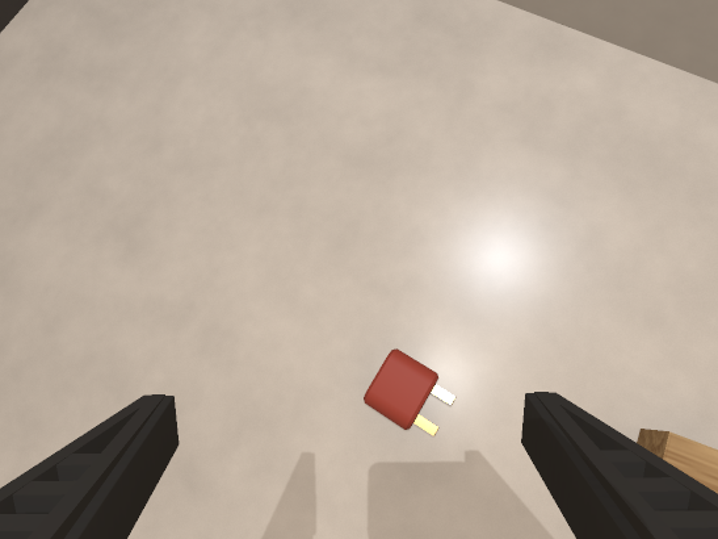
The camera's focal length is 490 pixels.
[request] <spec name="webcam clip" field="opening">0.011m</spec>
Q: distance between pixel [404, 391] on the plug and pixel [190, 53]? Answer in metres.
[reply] 0.355m
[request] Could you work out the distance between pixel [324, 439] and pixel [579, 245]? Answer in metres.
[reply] 0.219m
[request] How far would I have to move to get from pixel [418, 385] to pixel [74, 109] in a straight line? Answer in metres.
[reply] 0.399m
